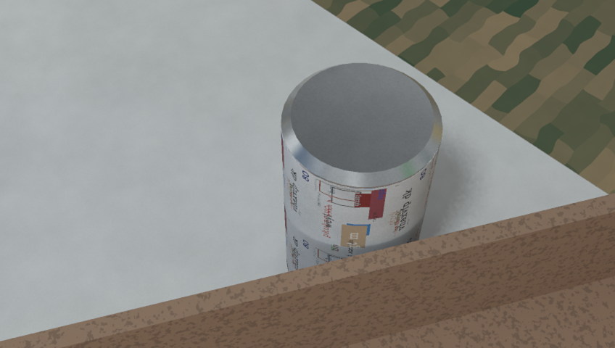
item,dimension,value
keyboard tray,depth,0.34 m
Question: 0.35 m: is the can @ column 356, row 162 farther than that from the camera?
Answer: No

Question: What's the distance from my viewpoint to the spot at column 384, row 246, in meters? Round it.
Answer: 0.34

